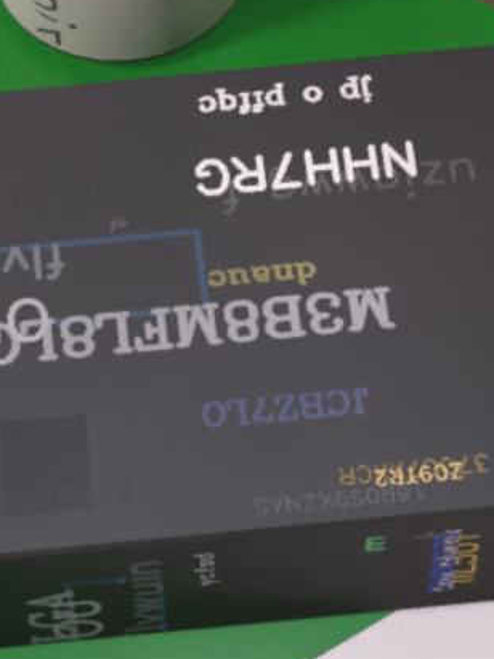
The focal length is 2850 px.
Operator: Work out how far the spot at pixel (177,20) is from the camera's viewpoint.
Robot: 0.571 m
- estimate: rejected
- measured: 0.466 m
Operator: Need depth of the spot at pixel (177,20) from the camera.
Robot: 0.466 m
